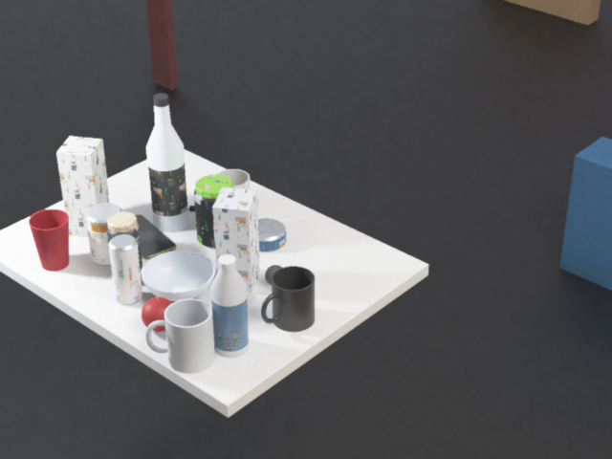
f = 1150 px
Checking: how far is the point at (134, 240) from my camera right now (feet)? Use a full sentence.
The camera sees the point at (134, 240) at a depth of 7.1ft.
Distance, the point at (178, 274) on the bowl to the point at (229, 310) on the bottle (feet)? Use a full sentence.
In the real scene, the point at (178, 274) on the bowl and the point at (229, 310) on the bottle are separated by 1ft, point to point.
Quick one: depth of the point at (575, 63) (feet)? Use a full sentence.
The distance from the camera to the point at (575, 63) is 15.8ft.
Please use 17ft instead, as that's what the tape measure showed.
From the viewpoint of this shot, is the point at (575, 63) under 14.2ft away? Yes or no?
no
